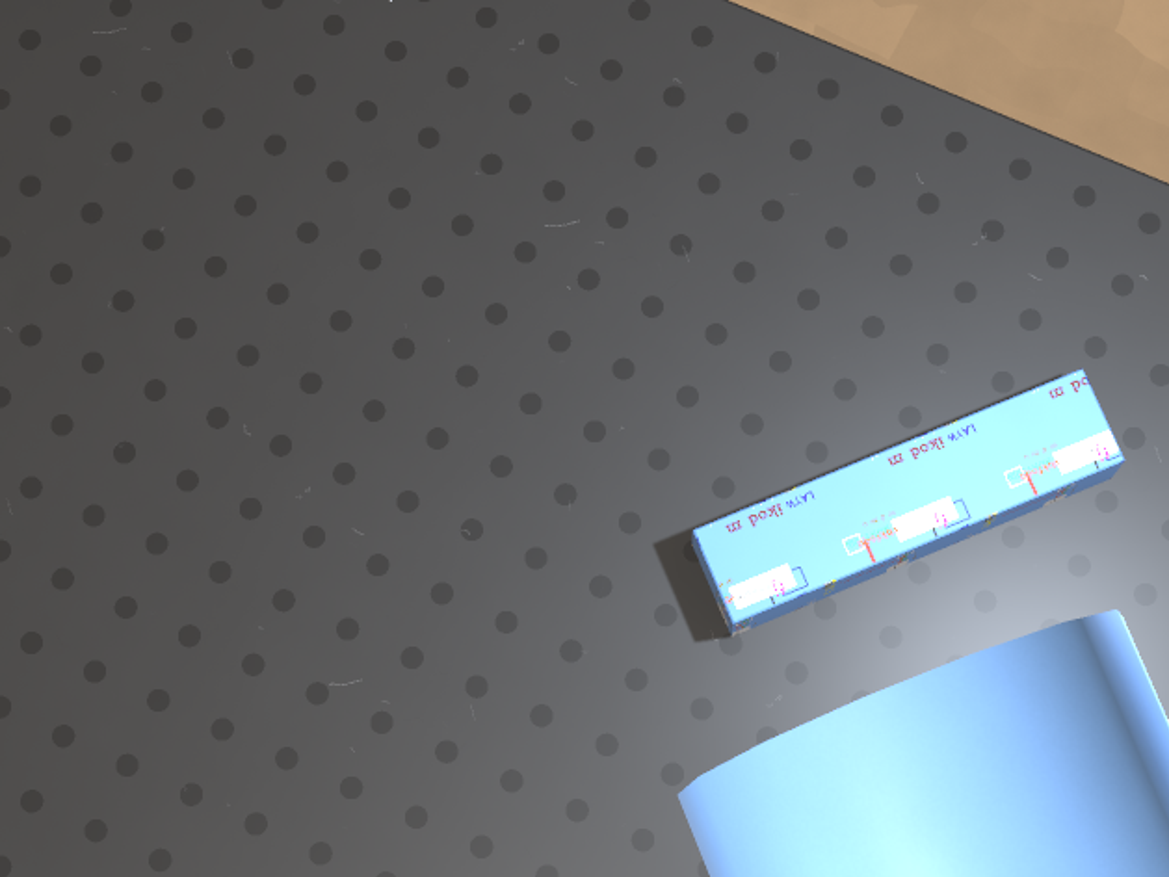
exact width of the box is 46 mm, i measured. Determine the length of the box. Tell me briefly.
179 mm.
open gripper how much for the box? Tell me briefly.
That's given as 46 mm.
